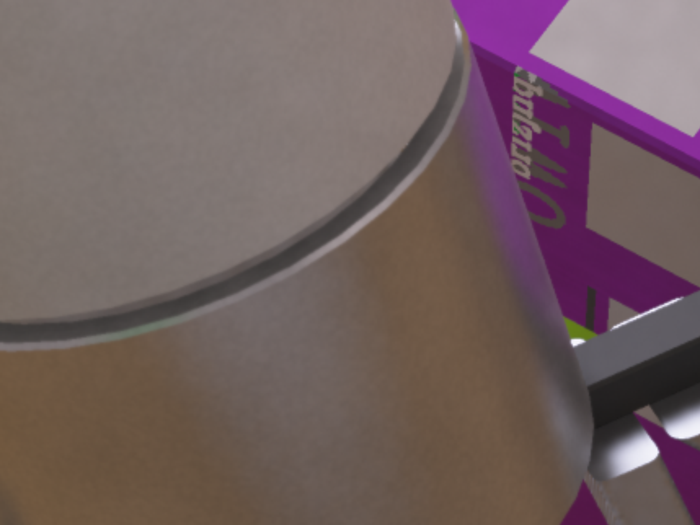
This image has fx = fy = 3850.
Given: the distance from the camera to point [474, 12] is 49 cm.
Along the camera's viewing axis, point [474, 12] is 49 cm out.
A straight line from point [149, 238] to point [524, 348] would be 5 cm long.
